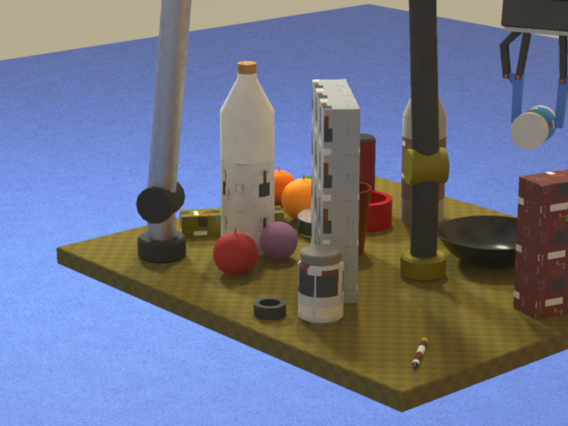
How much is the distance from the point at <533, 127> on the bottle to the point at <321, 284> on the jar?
Estimated: 0.5 metres.
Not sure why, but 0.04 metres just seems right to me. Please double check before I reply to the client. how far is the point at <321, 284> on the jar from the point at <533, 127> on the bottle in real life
~0.5 metres
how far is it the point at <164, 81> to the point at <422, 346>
0.61 metres or so.
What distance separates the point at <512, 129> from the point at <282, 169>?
About 3.69 metres.
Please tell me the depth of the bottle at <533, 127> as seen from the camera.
Depth: 1.93 metres.
